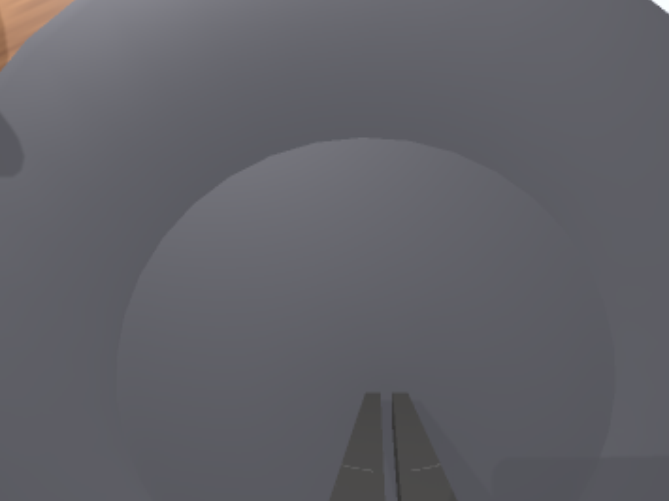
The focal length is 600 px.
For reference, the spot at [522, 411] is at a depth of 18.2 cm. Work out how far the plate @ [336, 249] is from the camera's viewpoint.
17.9 cm.
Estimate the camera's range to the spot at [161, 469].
18.9 cm.
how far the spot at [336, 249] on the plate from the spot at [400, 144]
3.6 cm.
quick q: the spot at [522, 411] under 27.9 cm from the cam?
Yes.
